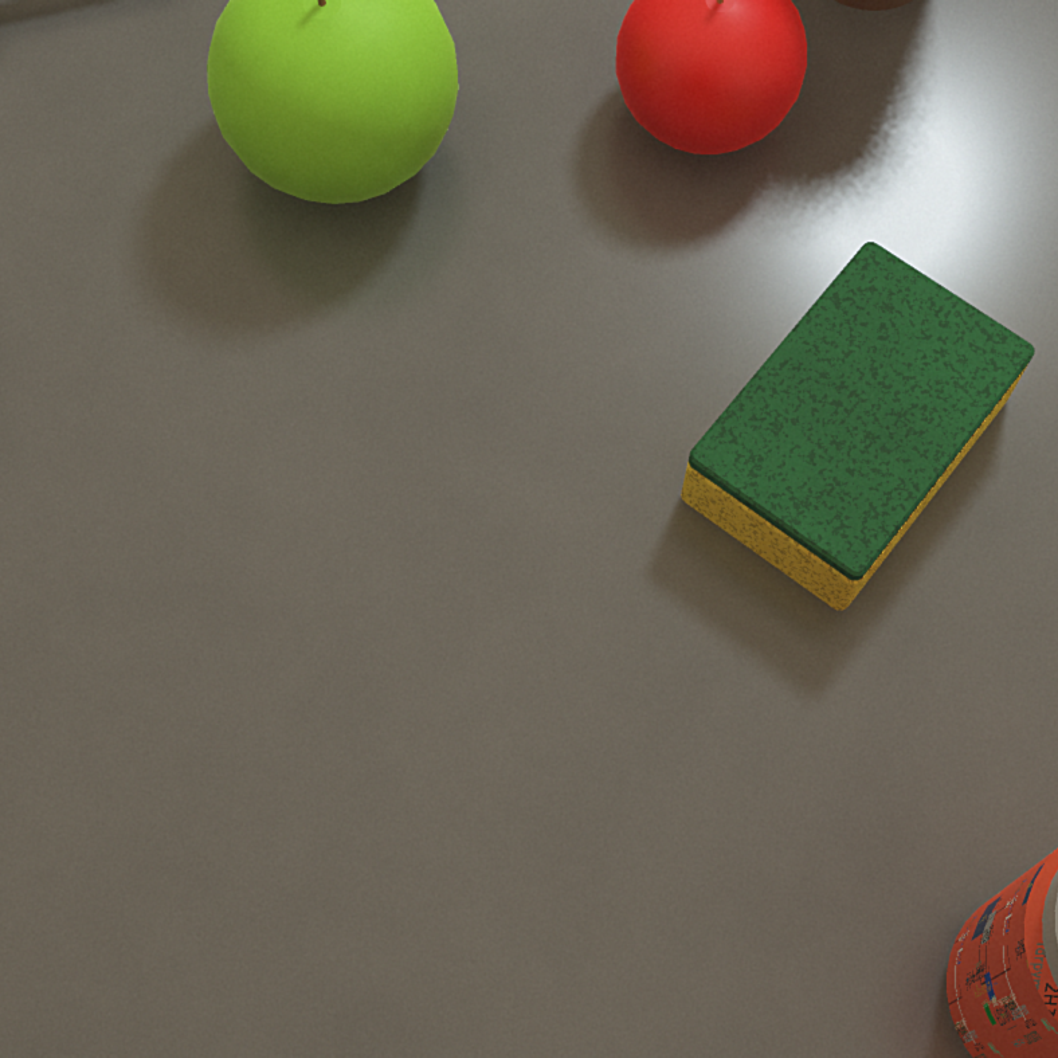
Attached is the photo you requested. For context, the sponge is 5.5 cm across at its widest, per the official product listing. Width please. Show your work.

Real size = 5.5 cm (from the question)
No estimate is needed, so the answer is 5.5 cm.
